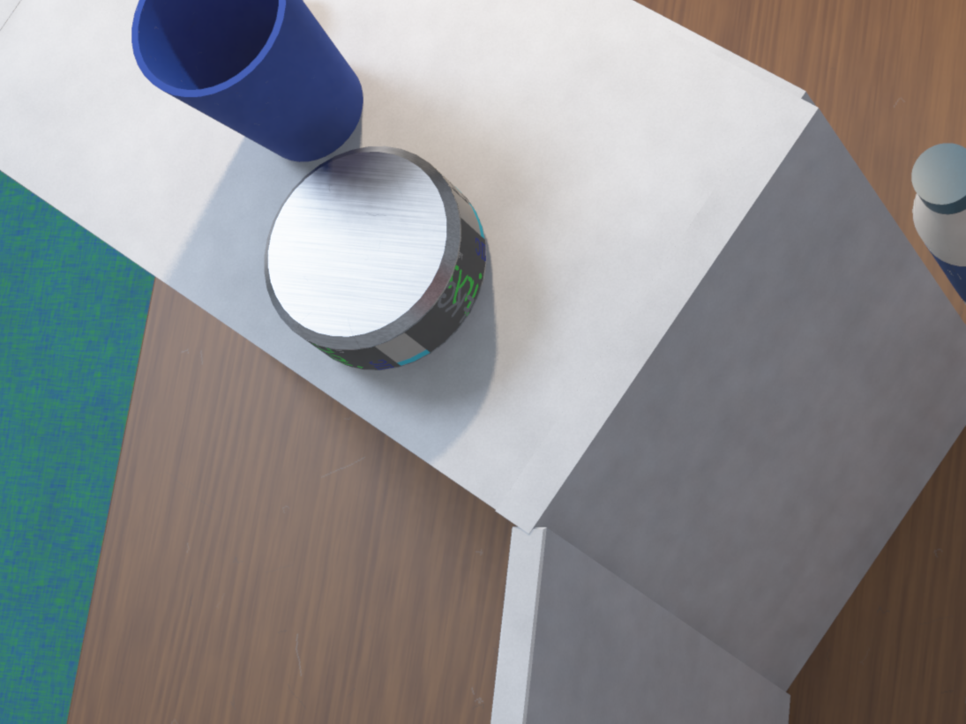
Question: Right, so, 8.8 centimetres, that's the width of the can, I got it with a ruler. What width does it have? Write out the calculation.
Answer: Physical size ≈ 8.8 cm (given)
So the width is 8.8 cm.
